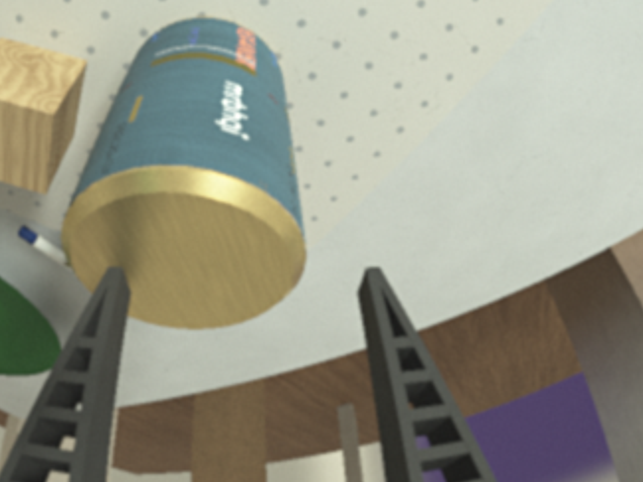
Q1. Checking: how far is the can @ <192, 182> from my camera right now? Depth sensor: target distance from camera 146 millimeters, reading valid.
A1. It's 146 millimeters.

